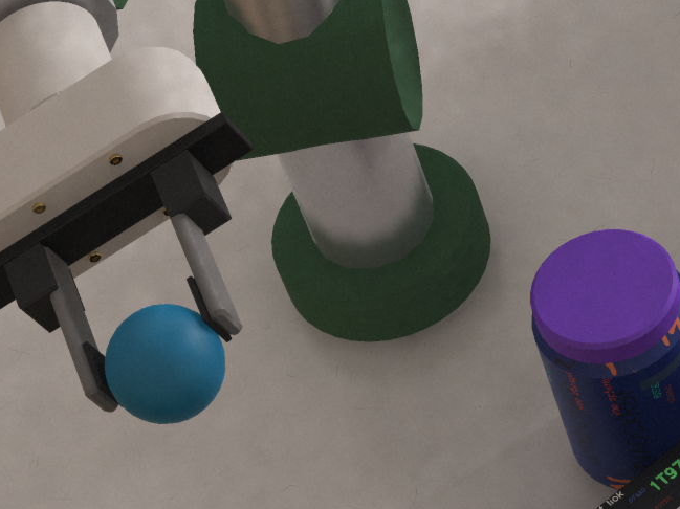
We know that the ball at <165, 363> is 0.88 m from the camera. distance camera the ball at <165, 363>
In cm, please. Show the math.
Distance: about 88.0 cm (from the question)
No estimate is needed, so the answer is 88.0 cm.
